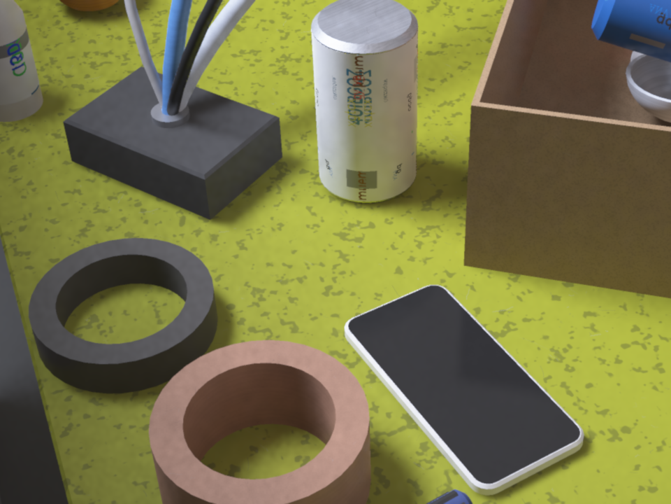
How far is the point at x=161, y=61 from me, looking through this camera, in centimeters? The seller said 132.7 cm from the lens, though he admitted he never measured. 94.7cm.
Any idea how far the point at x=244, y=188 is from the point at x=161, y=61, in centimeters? 18.4cm.
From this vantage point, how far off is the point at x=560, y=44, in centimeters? 94.1cm.
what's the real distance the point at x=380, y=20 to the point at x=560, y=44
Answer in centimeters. 24.7cm.
